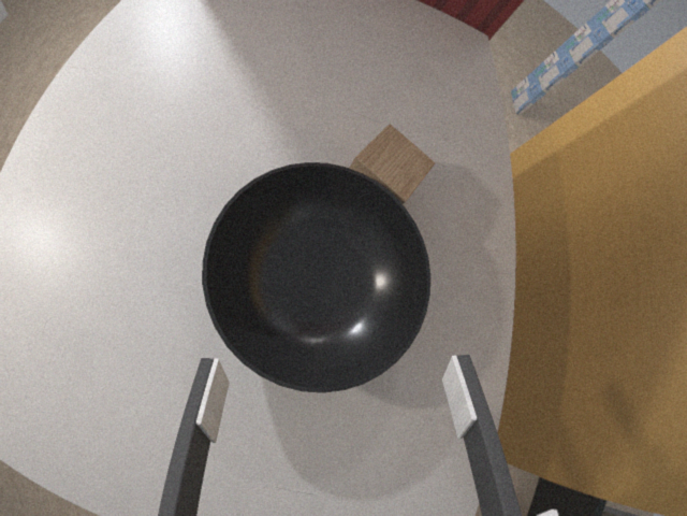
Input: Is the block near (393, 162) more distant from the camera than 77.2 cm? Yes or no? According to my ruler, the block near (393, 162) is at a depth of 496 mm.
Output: no
